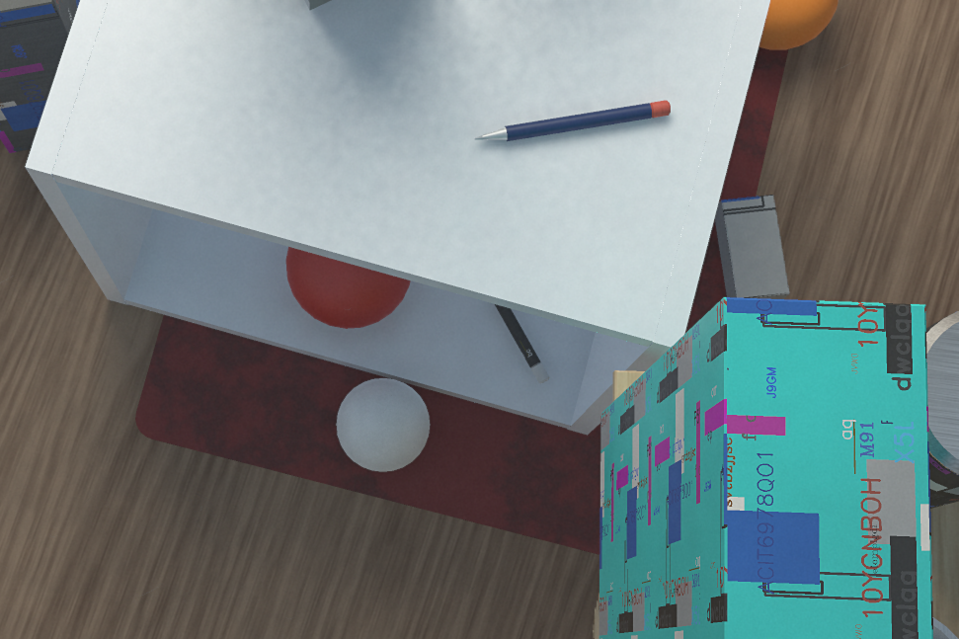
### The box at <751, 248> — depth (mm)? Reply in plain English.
The camera is 1025 mm from the box at <751, 248>.

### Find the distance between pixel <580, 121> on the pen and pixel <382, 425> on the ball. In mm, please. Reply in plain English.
approx 271 mm

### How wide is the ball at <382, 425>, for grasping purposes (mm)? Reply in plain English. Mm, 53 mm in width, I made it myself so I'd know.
No need to estimate: it's 53 mm.

